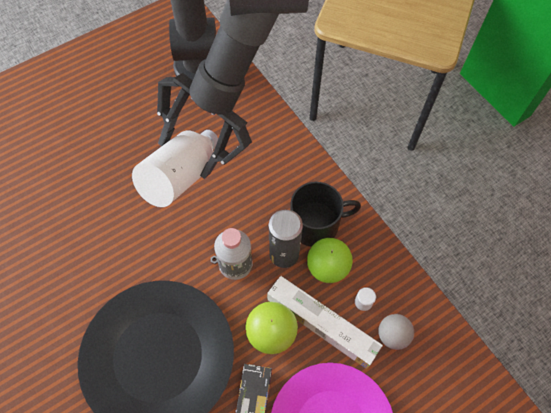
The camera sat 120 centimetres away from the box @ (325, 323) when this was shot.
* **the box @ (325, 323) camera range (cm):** 120
